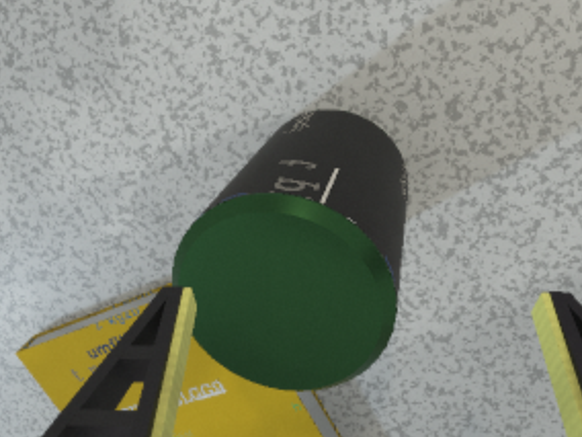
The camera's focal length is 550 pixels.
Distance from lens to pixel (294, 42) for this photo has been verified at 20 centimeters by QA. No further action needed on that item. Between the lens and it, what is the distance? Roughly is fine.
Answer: 20 centimeters.
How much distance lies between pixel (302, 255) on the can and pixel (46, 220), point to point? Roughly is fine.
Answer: 17 centimeters.
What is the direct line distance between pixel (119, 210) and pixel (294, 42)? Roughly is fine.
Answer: 11 centimeters.
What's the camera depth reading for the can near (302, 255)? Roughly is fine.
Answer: 13 centimeters.
